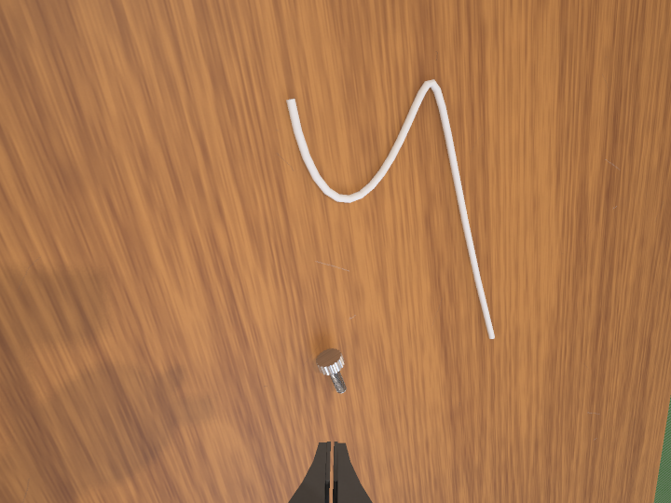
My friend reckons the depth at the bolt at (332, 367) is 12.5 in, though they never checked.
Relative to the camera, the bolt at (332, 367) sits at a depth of 15.7 in.
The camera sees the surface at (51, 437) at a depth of 12.9 in.
